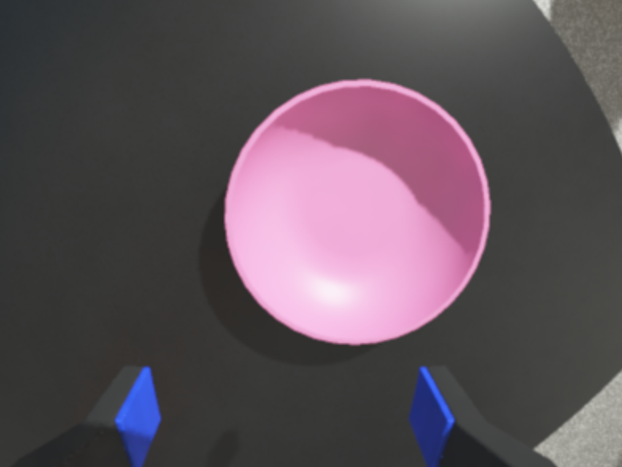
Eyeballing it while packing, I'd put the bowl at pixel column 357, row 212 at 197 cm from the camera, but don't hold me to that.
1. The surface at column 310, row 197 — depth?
23 cm
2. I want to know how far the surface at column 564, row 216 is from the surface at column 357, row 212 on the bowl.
17 cm
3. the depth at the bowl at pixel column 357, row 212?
24 cm
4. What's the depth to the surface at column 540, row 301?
27 cm
